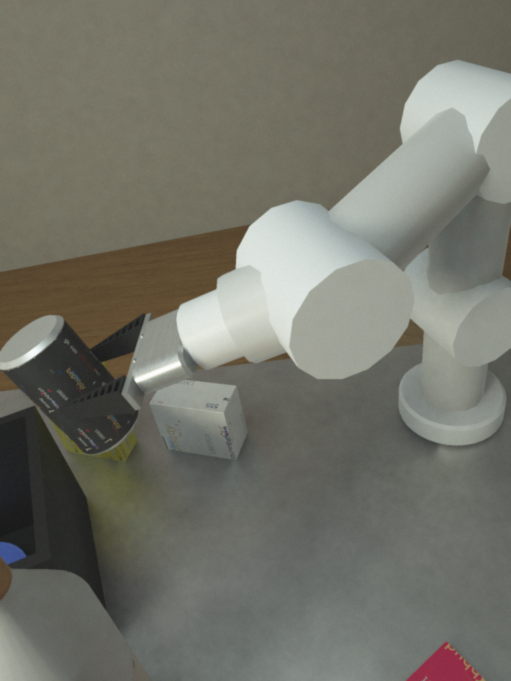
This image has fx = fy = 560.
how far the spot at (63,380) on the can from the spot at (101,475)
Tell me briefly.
It comes to 0.318 m.

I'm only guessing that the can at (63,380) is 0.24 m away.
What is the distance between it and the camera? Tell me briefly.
0.469 m.

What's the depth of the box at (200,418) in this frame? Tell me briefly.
Approximately 0.699 m.

